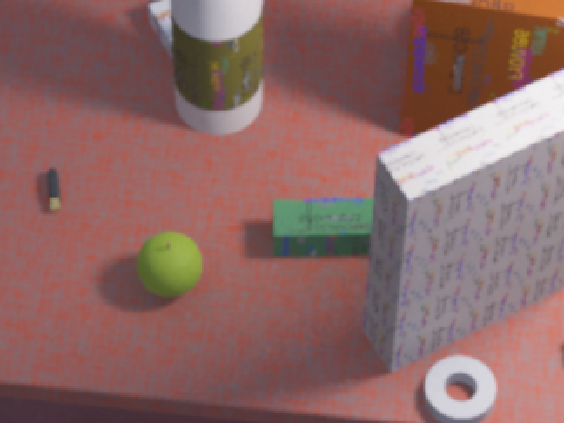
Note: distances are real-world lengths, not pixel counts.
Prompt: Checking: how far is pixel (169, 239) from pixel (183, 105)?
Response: Roughly 0.18 meters

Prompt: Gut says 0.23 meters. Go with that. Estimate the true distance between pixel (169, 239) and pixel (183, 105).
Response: Roughly 0.18 meters

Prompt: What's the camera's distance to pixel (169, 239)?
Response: Roughly 2.08 meters

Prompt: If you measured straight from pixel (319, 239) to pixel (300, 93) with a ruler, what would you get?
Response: Roughly 0.2 meters

